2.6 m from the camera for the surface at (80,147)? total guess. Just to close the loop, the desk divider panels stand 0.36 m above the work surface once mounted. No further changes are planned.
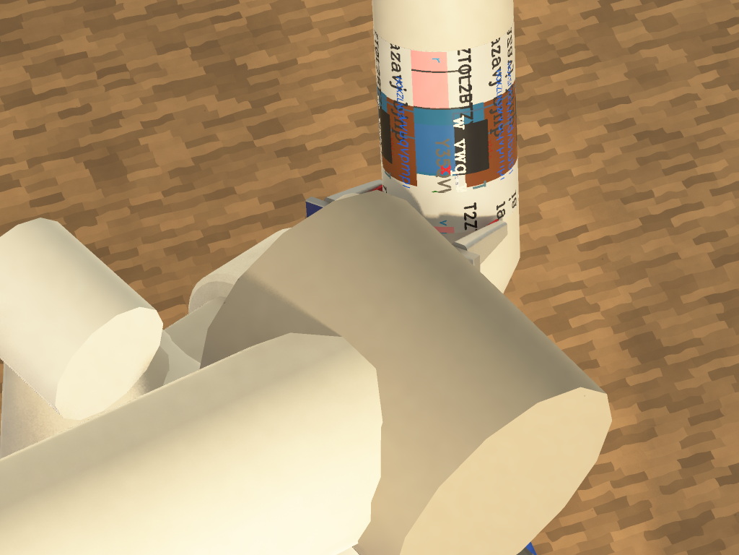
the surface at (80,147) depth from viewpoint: 3.15 m
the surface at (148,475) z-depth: 0.86 m
